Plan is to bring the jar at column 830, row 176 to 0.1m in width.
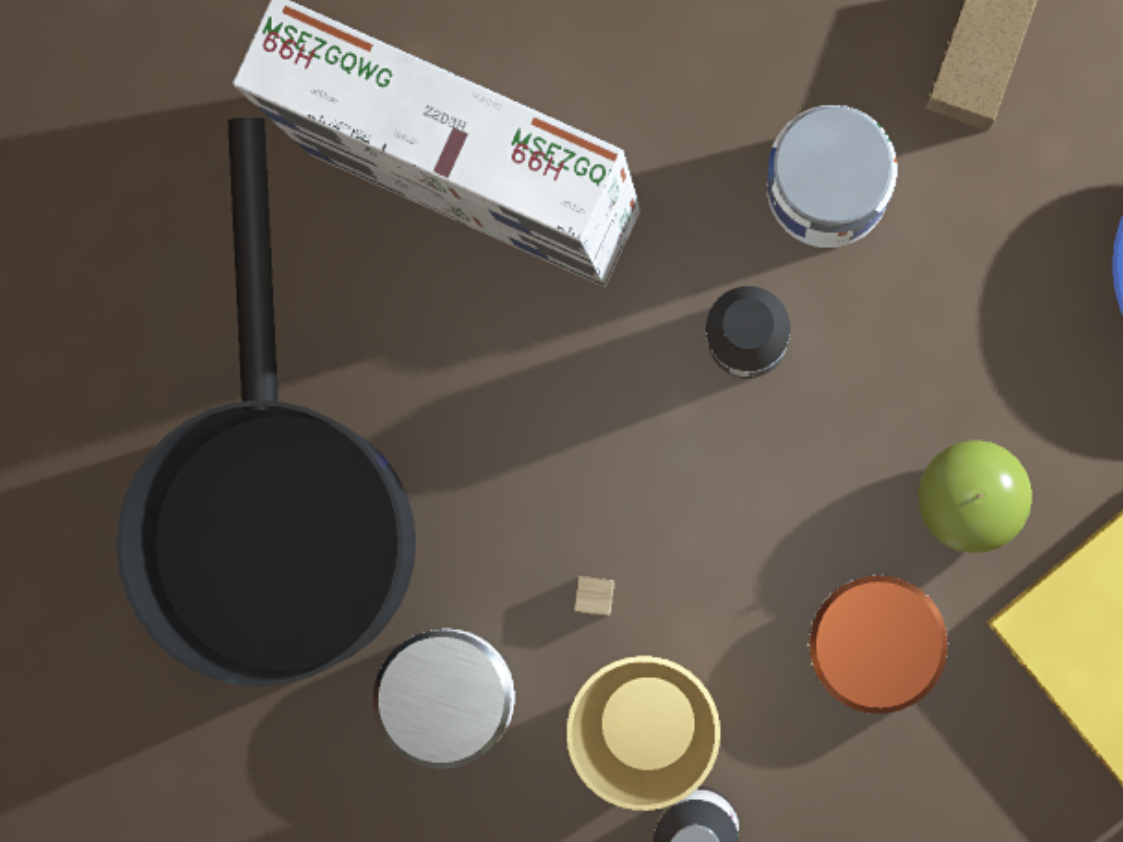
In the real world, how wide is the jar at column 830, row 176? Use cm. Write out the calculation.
Distance from the camera ≈ 173.0 cm
Edge pixels: (771, 156), (888, 195)
Apparent span = √((888 - 771)² + (195 - 156)²) = 123 px
Focal length ≈ 2940 px
Actual span = distance from the camera · apparent span / focal length = 173.0 · 123 / 2940 = 7.2 cm
